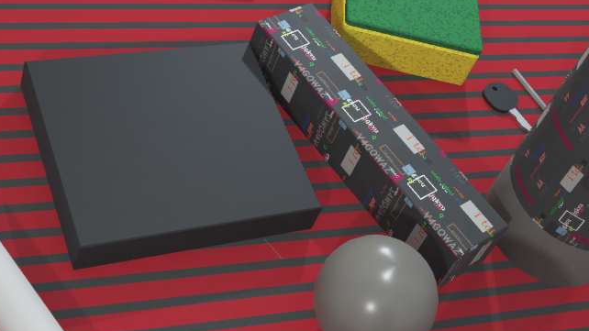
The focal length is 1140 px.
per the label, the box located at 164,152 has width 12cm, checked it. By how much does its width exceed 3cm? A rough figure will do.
9cm
